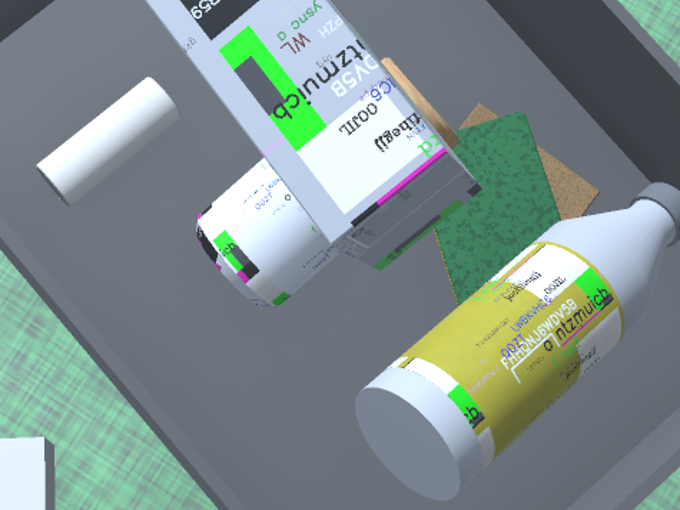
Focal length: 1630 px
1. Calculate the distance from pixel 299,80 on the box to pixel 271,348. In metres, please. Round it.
0.21 meters
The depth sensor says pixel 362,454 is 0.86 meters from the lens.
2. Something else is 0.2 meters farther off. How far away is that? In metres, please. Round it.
1.06 meters
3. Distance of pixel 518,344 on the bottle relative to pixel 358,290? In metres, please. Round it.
0.17 meters
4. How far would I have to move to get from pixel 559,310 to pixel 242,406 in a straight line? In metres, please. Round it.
0.2 meters
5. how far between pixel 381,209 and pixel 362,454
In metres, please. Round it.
0.21 meters
